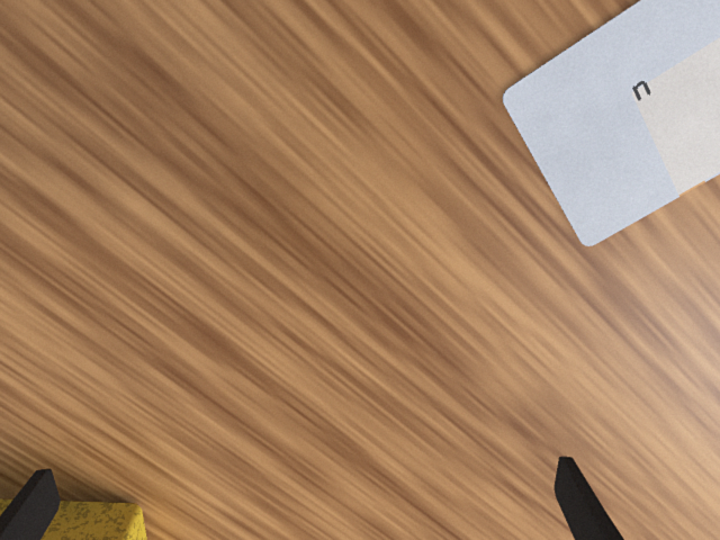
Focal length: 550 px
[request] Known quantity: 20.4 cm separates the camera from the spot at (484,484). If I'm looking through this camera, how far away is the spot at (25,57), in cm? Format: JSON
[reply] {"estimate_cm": 14.5}
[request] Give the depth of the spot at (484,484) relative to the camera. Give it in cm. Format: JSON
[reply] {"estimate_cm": 20.4}
